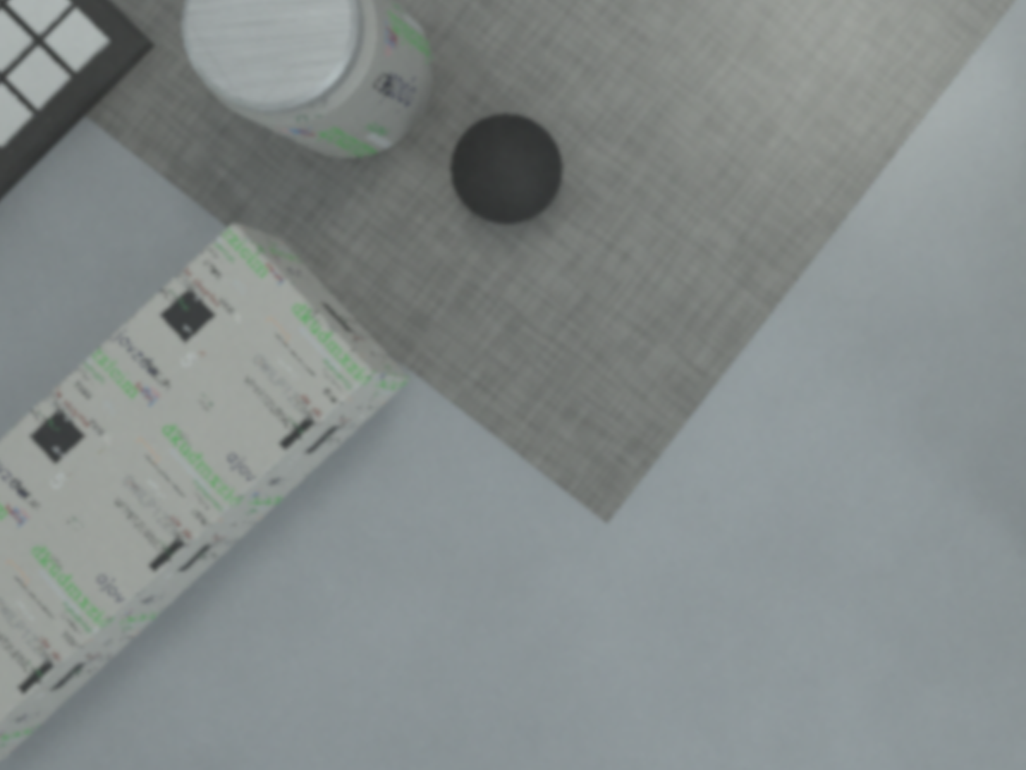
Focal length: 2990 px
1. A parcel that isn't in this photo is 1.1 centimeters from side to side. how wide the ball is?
approximately 3.8 centimeters
